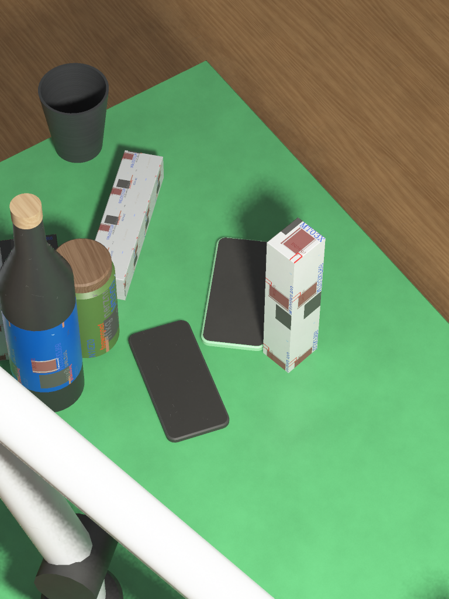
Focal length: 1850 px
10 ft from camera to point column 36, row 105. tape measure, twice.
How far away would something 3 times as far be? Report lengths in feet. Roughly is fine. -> 30 ft
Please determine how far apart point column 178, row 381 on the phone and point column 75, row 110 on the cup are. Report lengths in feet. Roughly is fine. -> 1 ft
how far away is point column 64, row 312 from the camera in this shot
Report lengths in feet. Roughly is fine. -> 5 ft
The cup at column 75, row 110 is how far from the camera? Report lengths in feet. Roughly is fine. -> 6 ft
